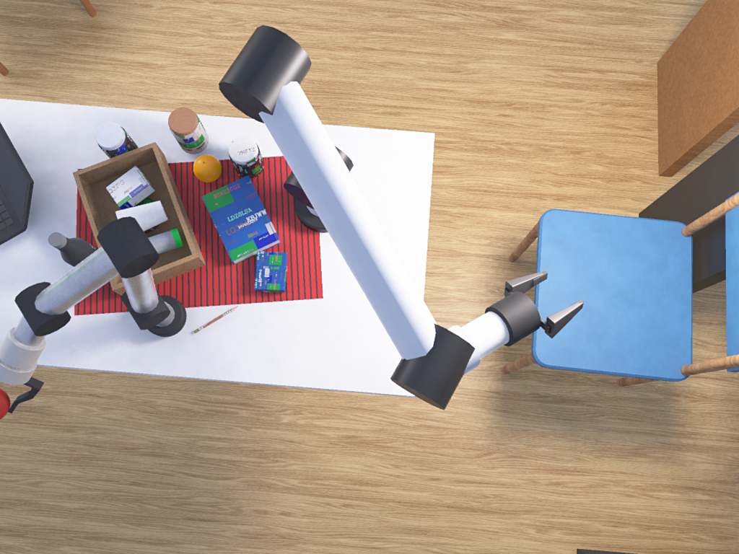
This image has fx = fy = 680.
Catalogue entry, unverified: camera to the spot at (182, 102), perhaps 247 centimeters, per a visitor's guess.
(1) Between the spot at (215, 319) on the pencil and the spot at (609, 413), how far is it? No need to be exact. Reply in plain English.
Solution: I'd say 135 centimeters.
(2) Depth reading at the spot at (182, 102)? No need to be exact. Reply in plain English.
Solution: About 244 centimeters from the camera.
